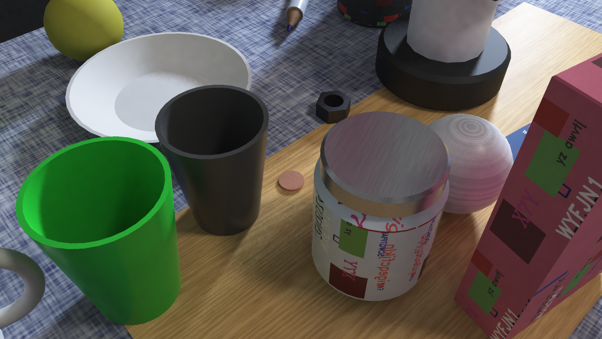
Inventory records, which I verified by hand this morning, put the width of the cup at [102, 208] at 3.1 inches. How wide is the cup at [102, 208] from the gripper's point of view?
3.1 inches

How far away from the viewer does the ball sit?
13.7 inches

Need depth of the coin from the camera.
16.6 inches

